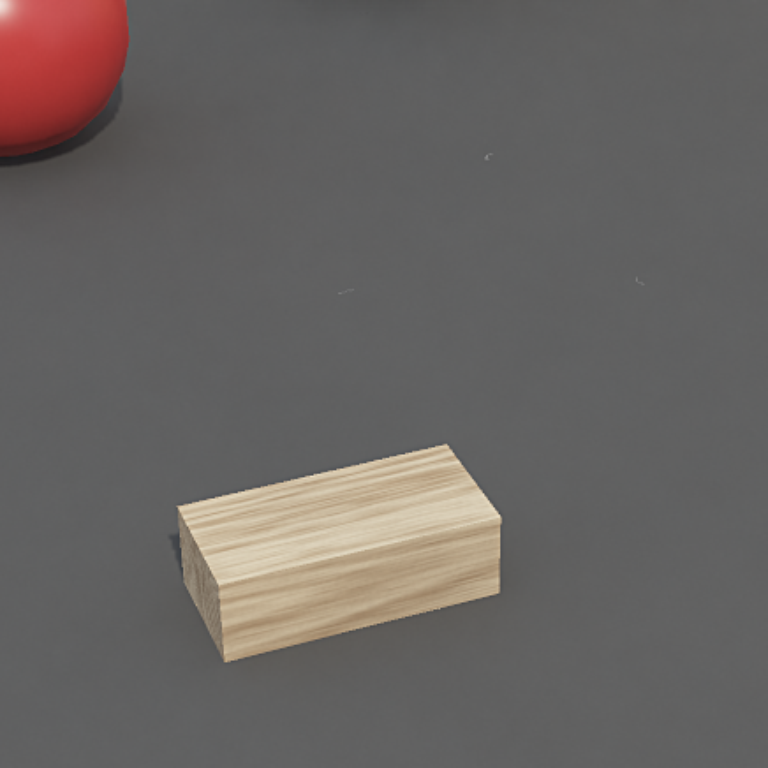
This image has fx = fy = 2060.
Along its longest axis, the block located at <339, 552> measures 2.2 inches.
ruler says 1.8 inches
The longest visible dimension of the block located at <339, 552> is 1.8 inches.
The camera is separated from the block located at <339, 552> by 11.2 inches.
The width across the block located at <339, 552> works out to 0.9 inches.
